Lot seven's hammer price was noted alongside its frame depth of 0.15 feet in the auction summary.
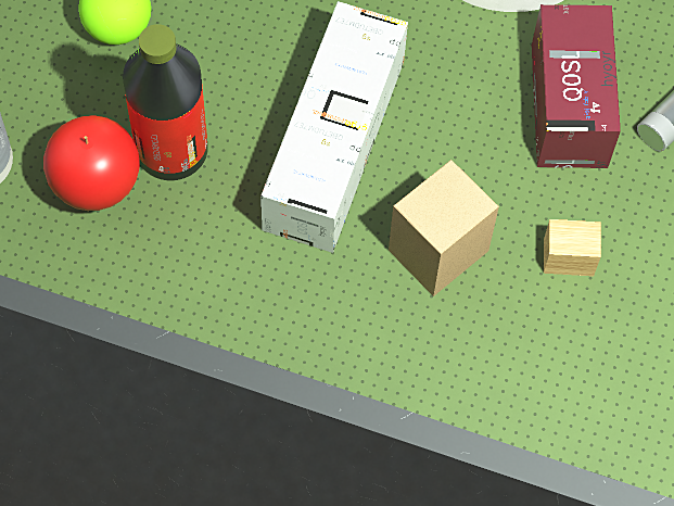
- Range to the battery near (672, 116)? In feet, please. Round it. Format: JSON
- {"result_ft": 5}
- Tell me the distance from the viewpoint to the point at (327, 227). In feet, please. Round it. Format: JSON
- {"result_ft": 5}
